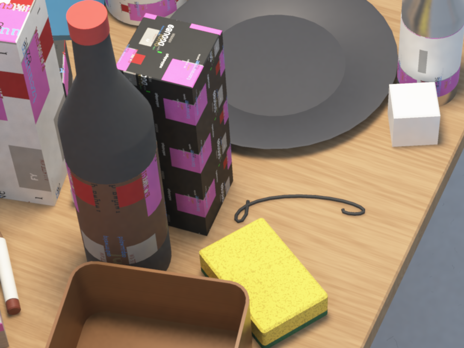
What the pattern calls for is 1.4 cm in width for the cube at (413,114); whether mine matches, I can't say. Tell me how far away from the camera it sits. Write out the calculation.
Real size ≈ 5.0 cm
Endpoints: (388, 115), (439, 113)
Size in the image = √((439 − 388)² + (115 − 113)²) = 51 px
Focal length ≈ 1400 px
Depth = focal length × real size ÷ size in the image = 1400 × 5.0 ÷ 51 = 137.3 cm
